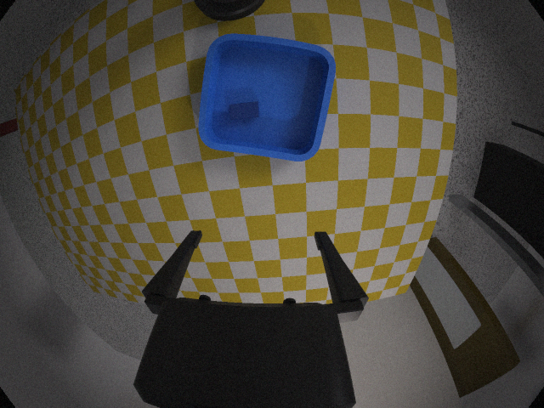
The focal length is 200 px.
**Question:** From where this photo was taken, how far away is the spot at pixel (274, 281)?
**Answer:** approx. 372 millimetres

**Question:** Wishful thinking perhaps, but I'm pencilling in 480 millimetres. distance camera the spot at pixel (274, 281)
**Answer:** approx. 372 millimetres

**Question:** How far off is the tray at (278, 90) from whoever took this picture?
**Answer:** approx. 217 millimetres

